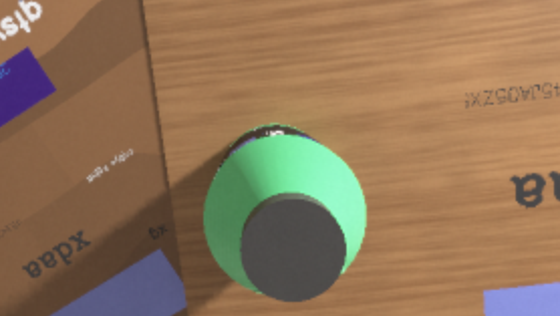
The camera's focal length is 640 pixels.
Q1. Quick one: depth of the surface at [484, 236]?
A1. Roughly 34.3 centimetres from the viewpoint.

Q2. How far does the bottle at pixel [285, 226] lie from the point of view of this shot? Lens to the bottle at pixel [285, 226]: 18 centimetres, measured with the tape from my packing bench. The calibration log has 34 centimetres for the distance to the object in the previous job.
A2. The depth is 18 centimetres.

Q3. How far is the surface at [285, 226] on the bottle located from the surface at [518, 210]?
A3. It comes to 20.9 centimetres.

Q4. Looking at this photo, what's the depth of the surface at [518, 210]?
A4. The camera is 34.6 centimetres from the surface at [518, 210].

